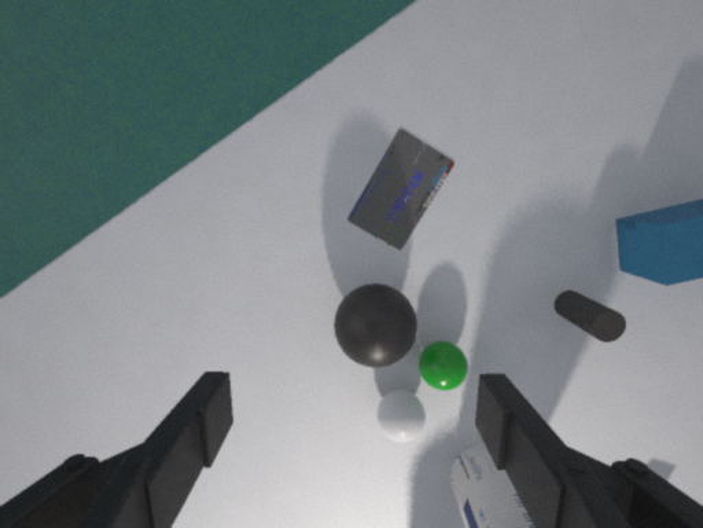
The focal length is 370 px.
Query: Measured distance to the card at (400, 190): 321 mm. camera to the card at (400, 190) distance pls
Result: From what you told me, 321 mm.
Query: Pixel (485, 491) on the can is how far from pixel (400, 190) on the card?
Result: It comes to 273 mm.
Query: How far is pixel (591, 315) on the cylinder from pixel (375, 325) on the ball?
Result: It comes to 175 mm.
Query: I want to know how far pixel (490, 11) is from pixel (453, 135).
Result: Straight line: 97 mm.
